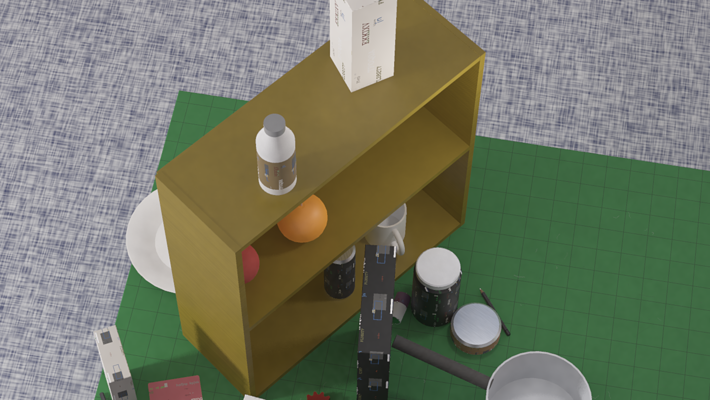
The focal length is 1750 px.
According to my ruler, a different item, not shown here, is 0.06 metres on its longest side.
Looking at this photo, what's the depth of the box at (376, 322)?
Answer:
2.65 metres
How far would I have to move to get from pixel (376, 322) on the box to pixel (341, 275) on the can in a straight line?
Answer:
0.27 metres
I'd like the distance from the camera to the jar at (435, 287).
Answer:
2.84 metres
